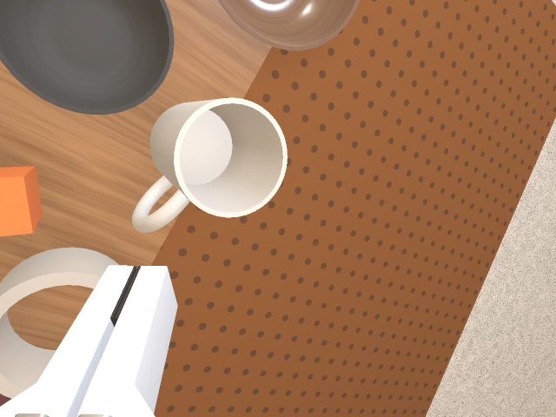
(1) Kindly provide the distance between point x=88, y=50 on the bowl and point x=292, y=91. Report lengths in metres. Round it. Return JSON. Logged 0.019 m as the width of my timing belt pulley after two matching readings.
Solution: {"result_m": 0.16}
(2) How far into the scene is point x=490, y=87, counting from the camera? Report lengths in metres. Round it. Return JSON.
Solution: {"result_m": 0.43}
